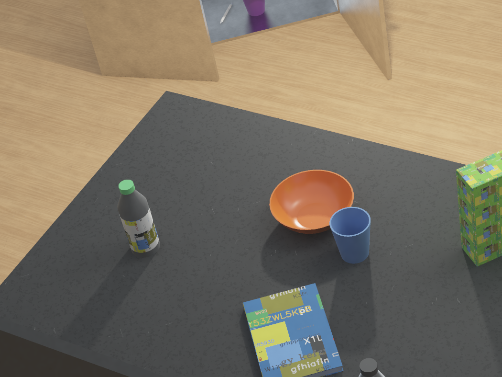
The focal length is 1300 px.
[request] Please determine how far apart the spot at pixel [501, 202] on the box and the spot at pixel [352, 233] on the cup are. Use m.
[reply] 0.32
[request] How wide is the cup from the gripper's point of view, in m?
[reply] 0.07
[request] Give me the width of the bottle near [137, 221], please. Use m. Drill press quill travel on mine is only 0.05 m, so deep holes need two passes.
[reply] 0.06
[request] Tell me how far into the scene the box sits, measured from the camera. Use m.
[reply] 2.43
